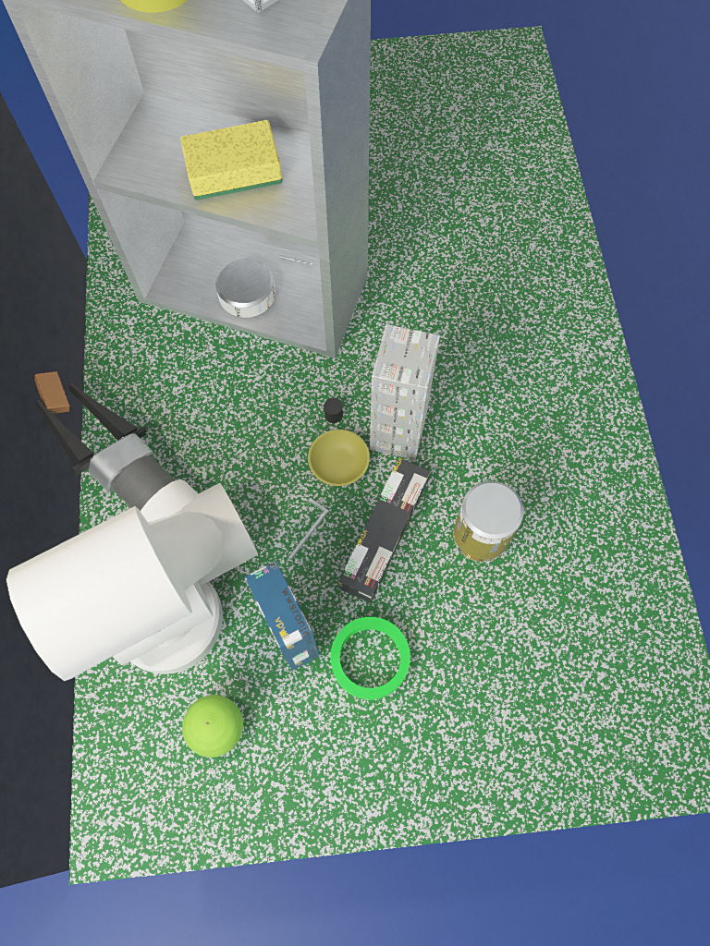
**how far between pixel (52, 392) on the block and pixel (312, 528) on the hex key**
Around 15.2 inches.

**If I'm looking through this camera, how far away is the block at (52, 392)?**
41.1 inches, roughly.

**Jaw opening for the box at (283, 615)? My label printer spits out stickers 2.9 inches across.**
1.5 inches or so.

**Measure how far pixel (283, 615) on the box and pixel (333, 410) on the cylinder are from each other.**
Approximately 13.7 inches.

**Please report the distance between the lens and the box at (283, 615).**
About 33.5 inches.

